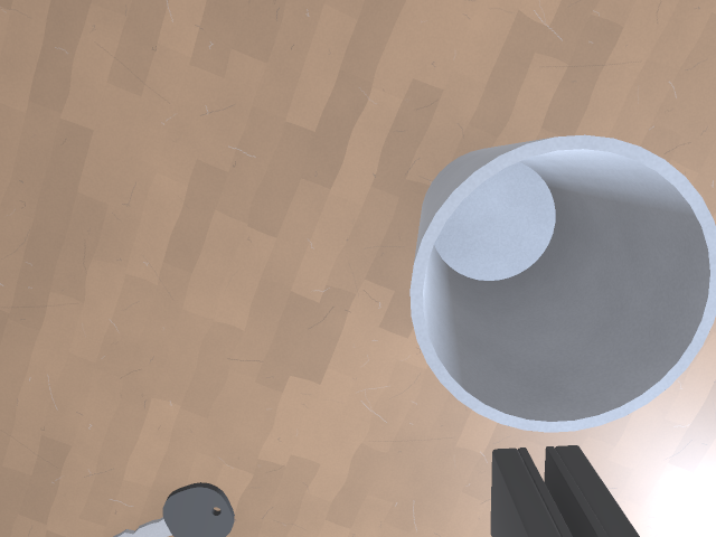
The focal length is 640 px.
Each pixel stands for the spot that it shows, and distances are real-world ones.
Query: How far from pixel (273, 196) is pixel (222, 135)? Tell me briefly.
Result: roughly 0.027 meters
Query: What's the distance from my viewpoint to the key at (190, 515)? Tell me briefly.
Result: 0.263 meters, roughly.
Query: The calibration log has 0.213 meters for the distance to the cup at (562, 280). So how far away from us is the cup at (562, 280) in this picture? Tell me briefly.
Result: 0.213 meters.
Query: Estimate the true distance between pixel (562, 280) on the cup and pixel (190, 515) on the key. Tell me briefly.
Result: Straight line: 0.176 meters.
